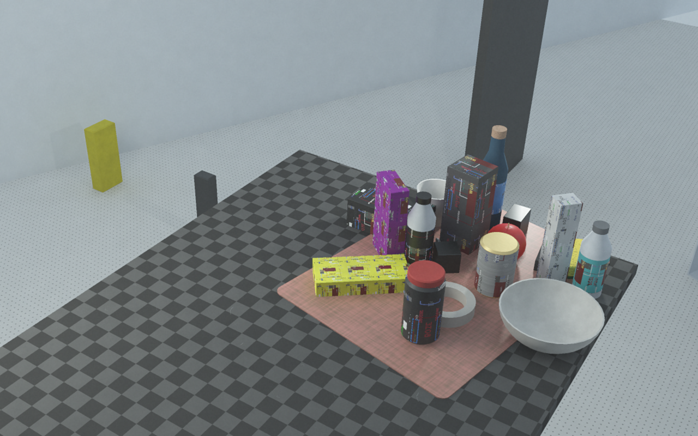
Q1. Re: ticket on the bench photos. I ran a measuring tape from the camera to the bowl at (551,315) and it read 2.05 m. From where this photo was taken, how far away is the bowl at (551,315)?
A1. That's 2.05 m.

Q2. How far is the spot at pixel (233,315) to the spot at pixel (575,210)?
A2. It comes to 0.87 m.

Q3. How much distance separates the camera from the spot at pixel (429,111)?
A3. That's 5.64 m.

